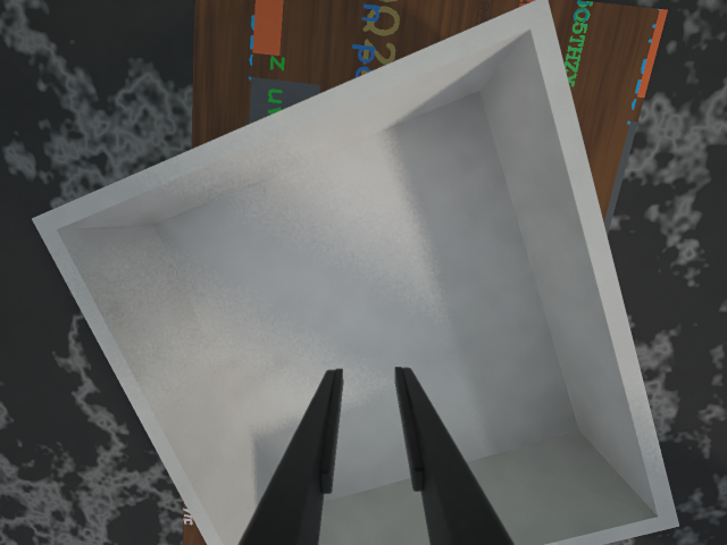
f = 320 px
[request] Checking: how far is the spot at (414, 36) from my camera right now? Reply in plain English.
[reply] The spot at (414, 36) sits 147 millimeters from the camera.
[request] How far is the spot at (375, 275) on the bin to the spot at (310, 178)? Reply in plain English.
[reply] Going straight from the spot at (375, 275) on the bin to the spot at (310, 178) covers 57 millimeters.
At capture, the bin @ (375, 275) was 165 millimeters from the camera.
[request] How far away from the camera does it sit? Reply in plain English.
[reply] The camera sees the bin @ (375, 275) at a depth of 165 millimeters.
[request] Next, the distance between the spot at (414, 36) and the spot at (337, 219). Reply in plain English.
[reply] As the crow flies, the spot at (414, 36) to the spot at (337, 219) is 90 millimeters.
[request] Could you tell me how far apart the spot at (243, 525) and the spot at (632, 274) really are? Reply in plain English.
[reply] The segment joining the spot at (243, 525) and the spot at (632, 274) has a length of 226 millimeters.
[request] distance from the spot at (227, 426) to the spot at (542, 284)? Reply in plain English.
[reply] In the real scene, the spot at (227, 426) and the spot at (542, 284) are separated by 173 millimeters, point to point.
